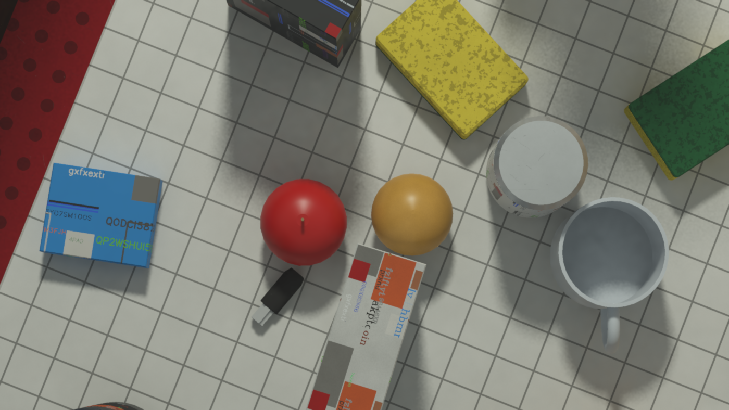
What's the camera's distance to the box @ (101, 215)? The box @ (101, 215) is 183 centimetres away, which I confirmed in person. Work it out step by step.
Distance = 183.0 cm, as given
So the depth is 183.0 cm.
